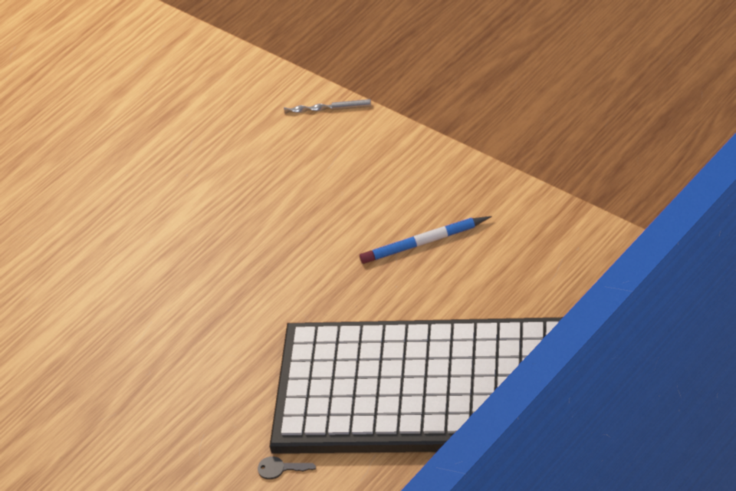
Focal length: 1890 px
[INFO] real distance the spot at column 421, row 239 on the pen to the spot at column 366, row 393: 18.1 centimetres
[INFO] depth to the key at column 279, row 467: 149.6 centimetres
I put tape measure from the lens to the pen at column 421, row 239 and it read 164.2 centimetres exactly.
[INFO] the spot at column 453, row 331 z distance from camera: 155.7 centimetres
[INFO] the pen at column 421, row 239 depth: 164.2 centimetres
